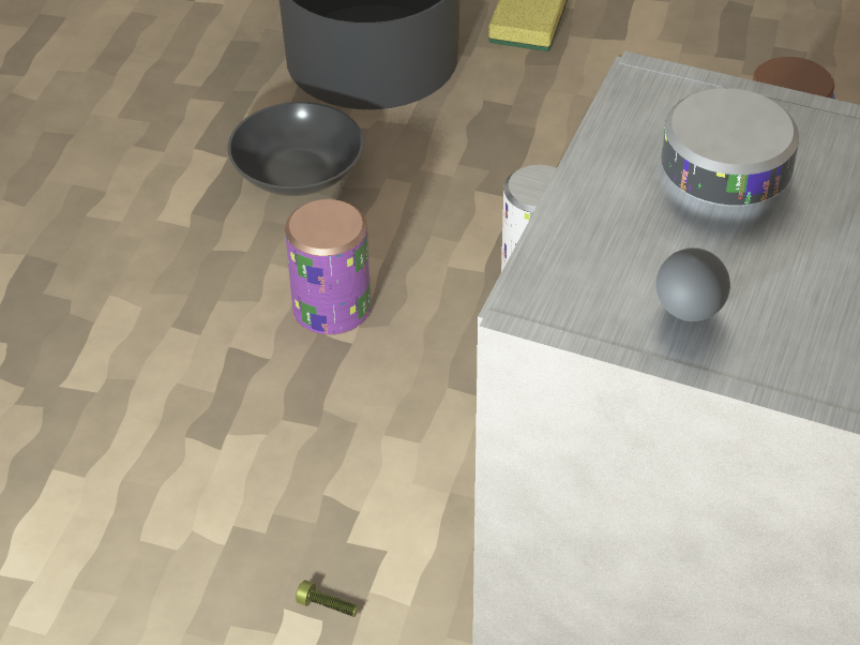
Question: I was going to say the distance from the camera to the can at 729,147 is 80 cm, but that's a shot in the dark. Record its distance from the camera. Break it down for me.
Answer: Actual size ~ 8.2 cm
Endpoints: (663, 139), (794, 155)
Size in pixels = sqrt((794 - 663)**2 + (155 - 139)**2) = 132 px
Focal length ~ 1610 px
Depth = focal length * actual size / size in pixels = 1610 * 8.2 / 132 = 100.0 cm
